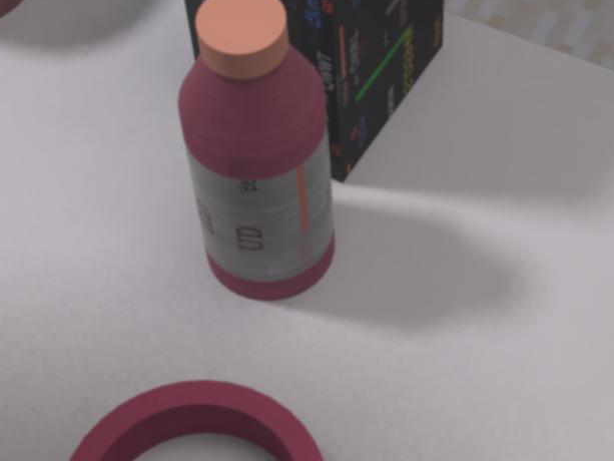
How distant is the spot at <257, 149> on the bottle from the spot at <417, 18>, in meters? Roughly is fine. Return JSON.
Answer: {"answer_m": 0.13}
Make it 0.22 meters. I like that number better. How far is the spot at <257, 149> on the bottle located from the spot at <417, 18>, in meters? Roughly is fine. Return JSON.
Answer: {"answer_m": 0.13}
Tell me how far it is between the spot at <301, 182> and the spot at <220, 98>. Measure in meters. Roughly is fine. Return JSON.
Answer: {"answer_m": 0.05}
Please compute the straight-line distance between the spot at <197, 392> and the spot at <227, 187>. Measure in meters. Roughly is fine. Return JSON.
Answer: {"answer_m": 0.08}
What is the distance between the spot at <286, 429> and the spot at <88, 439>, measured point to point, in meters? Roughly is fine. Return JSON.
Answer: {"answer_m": 0.07}
